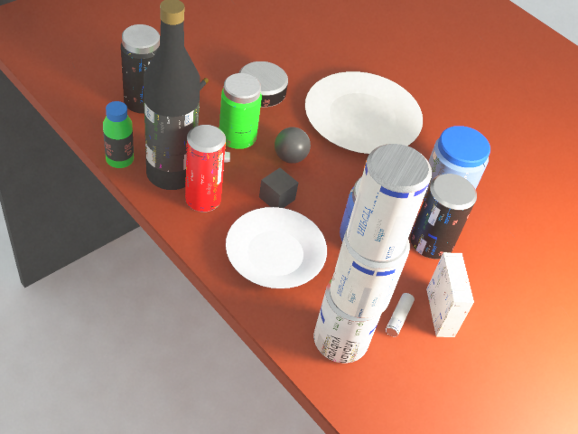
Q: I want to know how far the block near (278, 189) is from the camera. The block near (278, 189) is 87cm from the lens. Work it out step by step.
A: Distance = 87.0 cm (from the question)
There's nothing to calculate: the depth is 87.0 cm.
